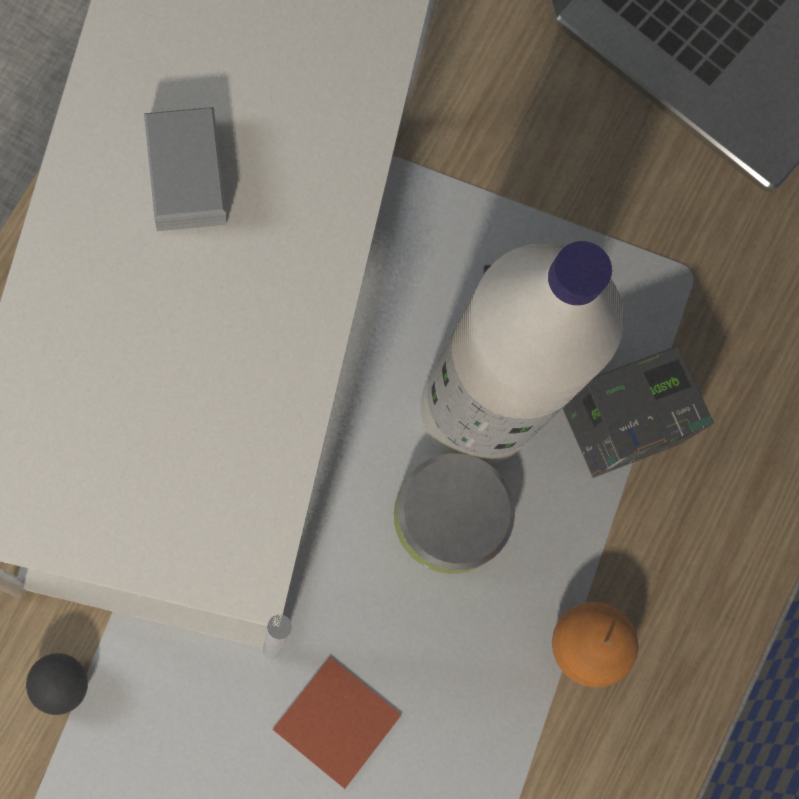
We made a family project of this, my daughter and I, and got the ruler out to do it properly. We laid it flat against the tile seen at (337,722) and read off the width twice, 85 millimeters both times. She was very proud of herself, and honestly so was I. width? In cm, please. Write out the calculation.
Real size = 8.5 cm (from the question)
So the width is 8.5 cm.
